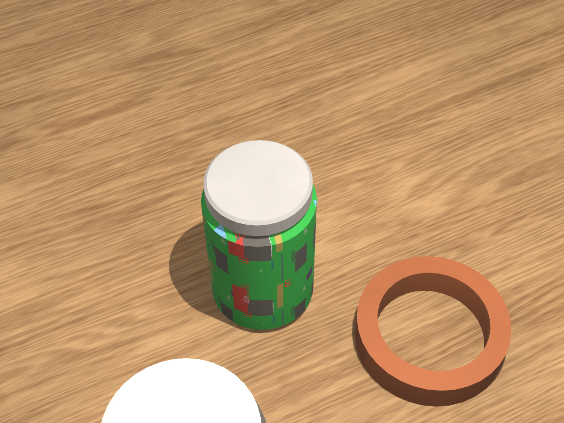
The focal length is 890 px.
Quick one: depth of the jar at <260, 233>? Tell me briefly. Roughly 0.532 meters from the viewpoint.
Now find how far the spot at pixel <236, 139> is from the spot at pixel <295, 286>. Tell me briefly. Around 0.186 meters.
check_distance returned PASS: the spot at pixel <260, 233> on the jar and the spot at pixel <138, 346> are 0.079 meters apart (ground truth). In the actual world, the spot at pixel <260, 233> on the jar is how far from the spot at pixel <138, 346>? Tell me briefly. It's 0.079 meters.
